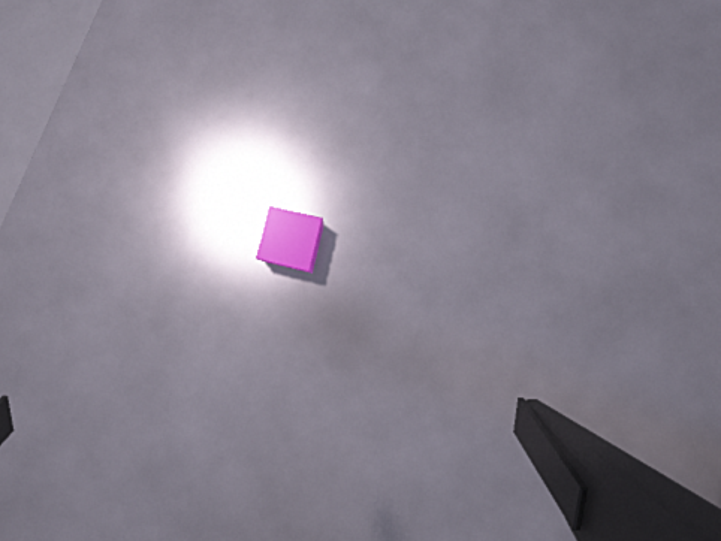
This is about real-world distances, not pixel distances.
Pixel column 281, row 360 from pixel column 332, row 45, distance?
28.9 cm
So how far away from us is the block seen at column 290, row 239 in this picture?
39.1 cm
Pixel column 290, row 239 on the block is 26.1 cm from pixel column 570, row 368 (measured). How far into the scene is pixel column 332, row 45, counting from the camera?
44.1 cm
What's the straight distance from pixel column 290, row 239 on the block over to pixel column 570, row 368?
26.1 cm
